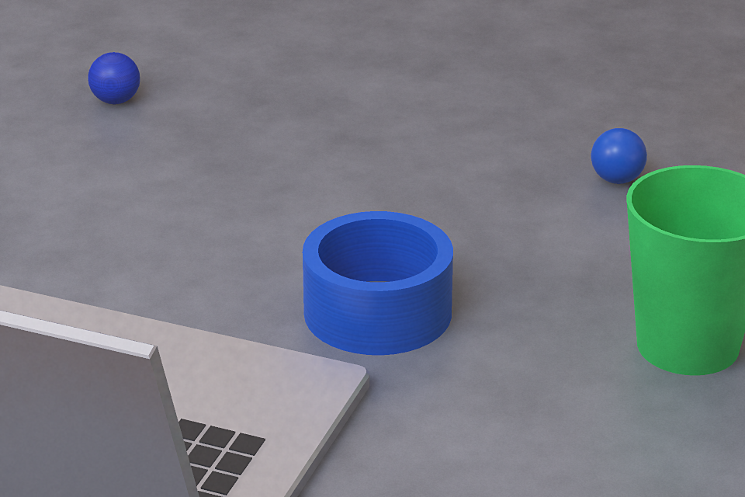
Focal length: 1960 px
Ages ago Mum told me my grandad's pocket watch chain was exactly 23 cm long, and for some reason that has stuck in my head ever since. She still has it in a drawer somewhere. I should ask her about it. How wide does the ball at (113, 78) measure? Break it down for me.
Distance from the camera ≈ 149.3 cm
Opposite edges: (91, 66), (136, 89)
Span in the image = √((136 − 91)² + (89 − 66)²) = 51 px
True span = distance from the camera × span in the image / focal length = 149.3 × 51 / 1960 = 3.9 cm
